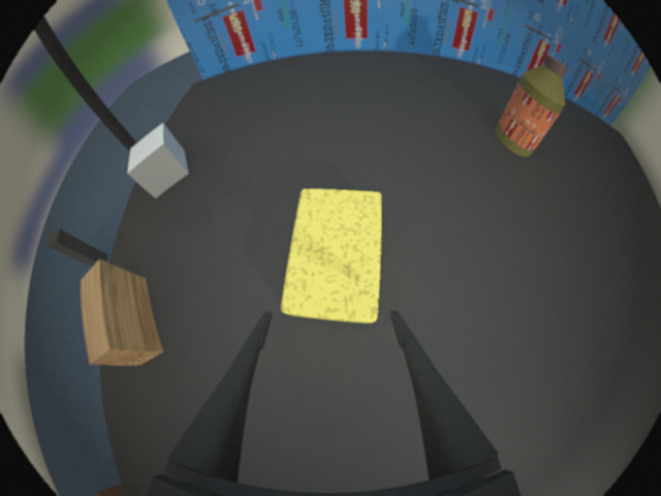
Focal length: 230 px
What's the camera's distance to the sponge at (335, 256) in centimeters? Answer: 15.8 cm
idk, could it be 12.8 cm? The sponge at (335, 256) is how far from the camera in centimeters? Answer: 15.8 cm
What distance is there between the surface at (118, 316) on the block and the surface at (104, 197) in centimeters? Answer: 219.8 cm
